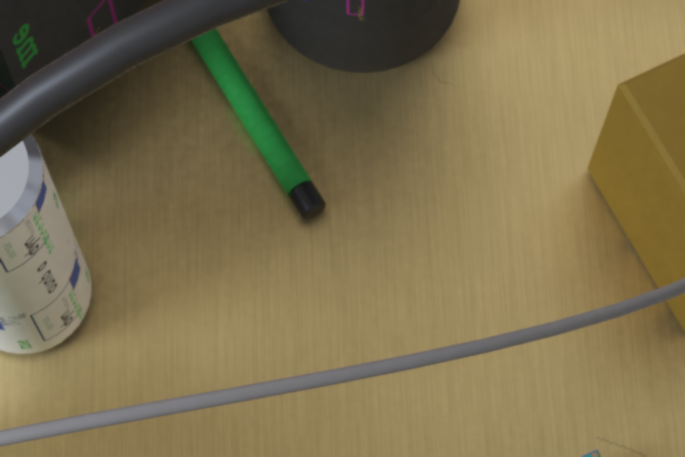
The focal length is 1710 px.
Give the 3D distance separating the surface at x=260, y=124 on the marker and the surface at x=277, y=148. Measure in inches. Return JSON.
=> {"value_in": 0.5}
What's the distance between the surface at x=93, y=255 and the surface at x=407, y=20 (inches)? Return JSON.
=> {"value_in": 6.4}
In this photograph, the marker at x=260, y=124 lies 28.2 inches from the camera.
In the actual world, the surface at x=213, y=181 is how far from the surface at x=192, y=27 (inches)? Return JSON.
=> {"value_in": 13.8}
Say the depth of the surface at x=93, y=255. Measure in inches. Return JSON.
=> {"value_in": 27.9}
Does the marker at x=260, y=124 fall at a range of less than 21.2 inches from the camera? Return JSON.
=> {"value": false}
